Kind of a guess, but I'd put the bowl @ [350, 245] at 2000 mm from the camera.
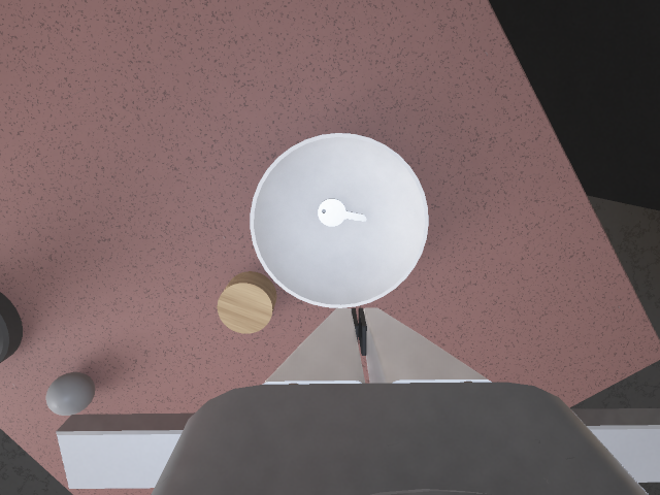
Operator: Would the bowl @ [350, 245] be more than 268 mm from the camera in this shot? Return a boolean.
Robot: true
